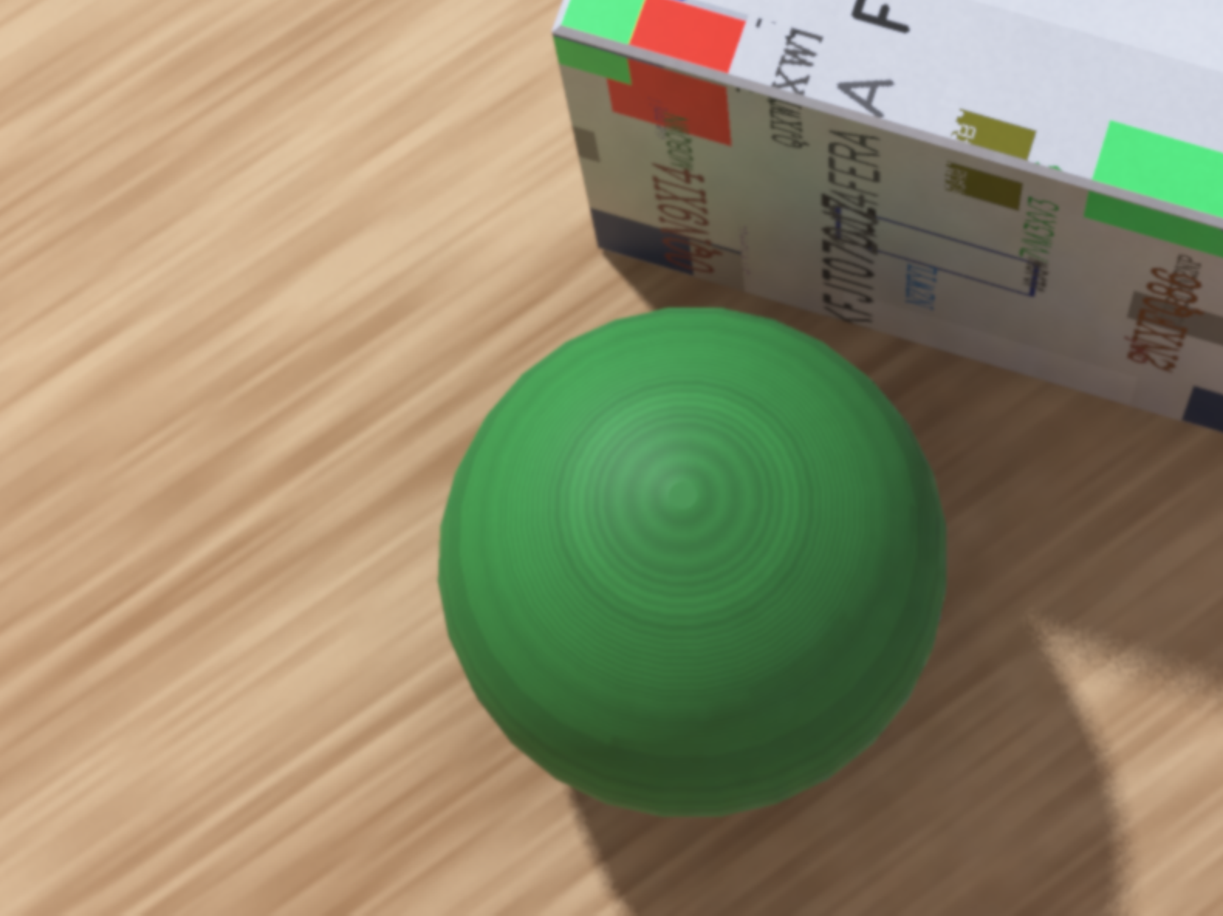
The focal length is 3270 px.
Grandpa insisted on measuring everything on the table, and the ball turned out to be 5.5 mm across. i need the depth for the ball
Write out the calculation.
5.5 mm can't be right, so I'll go by the picture.
True size ≈ 5.5 cm
Opposite edges: (438, 562), (946, 562)
Size in the image = 946 - 438 = 508 px
Distance = focal length × true size / size in the image = 3270 × 5.5 / 508 = 35.4 cm
